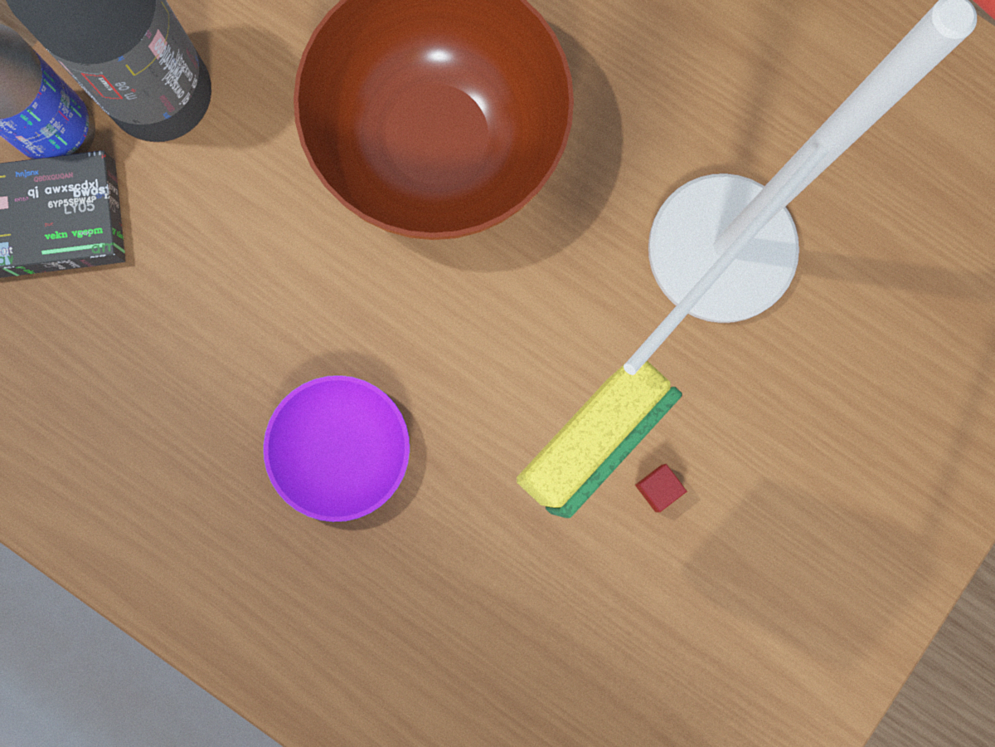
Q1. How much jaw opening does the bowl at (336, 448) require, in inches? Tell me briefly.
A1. I'd say 3.8 inches.

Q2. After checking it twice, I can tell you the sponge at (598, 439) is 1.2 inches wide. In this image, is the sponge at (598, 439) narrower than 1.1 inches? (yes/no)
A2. no

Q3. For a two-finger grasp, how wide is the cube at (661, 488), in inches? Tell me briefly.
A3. 1.1 inches wide.

